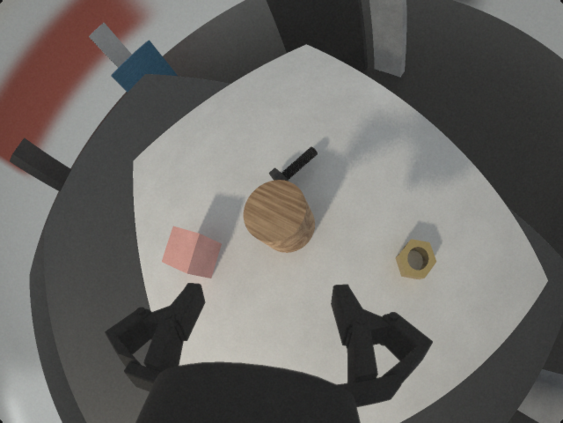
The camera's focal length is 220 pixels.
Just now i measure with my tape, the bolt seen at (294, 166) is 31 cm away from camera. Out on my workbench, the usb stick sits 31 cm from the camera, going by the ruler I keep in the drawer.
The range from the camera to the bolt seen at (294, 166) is 31 cm.
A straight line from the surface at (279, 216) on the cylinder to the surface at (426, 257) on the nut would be 18.6 cm long.
